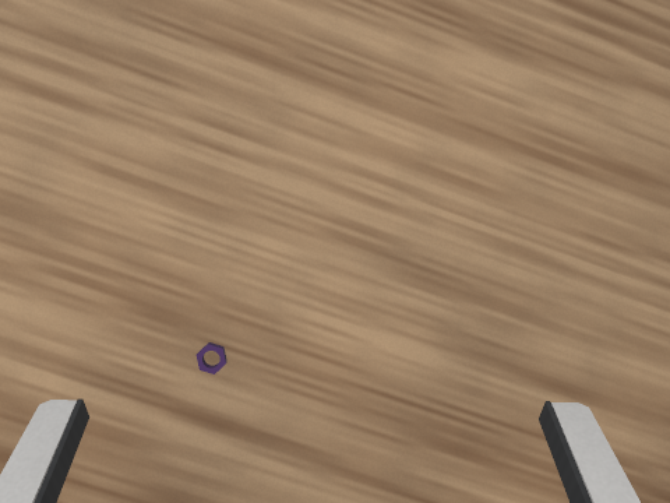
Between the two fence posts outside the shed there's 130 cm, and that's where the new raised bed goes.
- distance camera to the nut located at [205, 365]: 19.8 cm.
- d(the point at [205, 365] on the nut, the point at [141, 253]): 4.6 cm.
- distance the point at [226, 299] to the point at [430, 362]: 8 cm.
